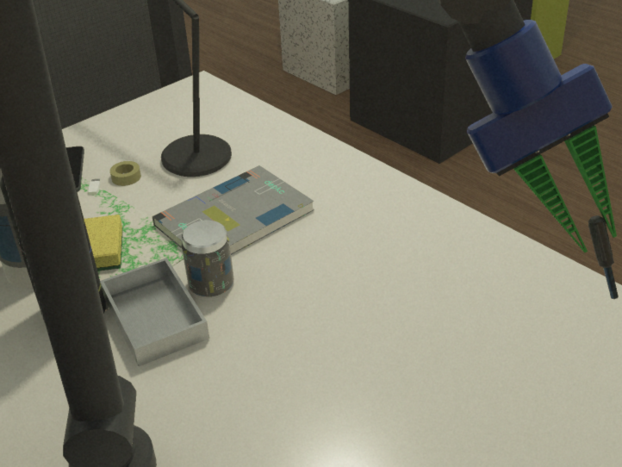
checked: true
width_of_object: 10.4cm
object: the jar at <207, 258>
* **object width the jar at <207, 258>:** 10.4cm
